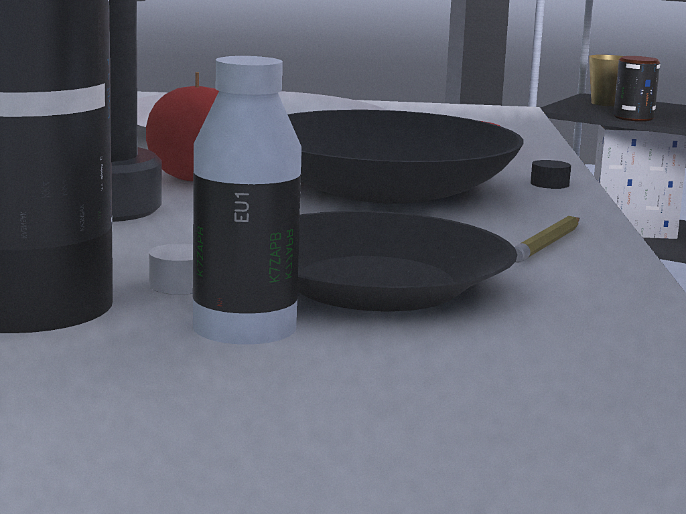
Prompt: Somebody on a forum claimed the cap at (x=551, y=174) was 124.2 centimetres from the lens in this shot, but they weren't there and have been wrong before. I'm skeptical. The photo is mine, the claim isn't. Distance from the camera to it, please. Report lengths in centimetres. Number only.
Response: 92.6

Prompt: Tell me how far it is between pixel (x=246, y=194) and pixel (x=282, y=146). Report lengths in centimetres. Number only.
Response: 2.7

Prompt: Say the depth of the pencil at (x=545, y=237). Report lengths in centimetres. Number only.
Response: 77

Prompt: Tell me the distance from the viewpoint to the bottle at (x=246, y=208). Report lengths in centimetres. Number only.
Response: 57.9

